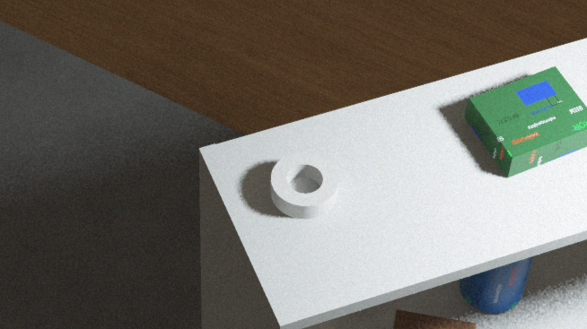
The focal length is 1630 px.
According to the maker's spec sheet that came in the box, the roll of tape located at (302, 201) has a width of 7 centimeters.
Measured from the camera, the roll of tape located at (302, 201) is 168 centimeters away.
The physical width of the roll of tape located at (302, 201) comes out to 7 centimeters.
